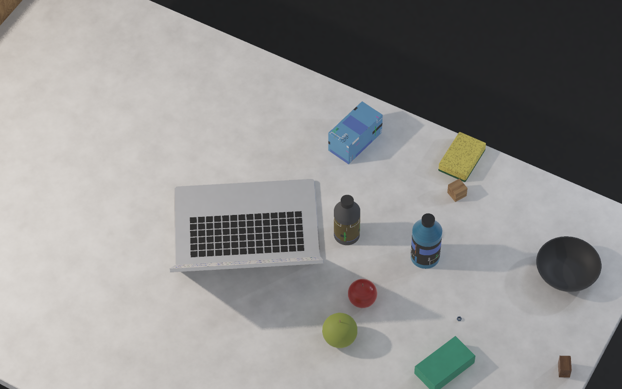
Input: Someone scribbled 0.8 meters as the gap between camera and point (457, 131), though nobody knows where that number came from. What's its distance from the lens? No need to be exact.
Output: 4.8 meters, roughly.
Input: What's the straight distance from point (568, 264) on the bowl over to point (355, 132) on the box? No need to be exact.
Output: Around 0.6 meters.
